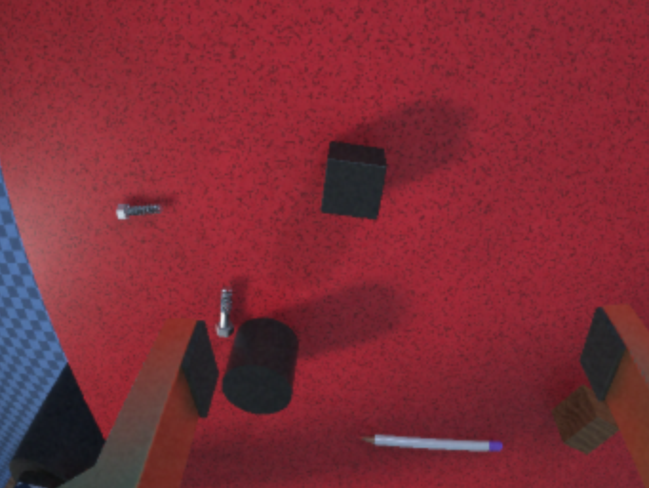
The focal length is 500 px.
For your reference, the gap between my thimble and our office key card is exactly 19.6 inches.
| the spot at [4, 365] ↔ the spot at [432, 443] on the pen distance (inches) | 56.4 |
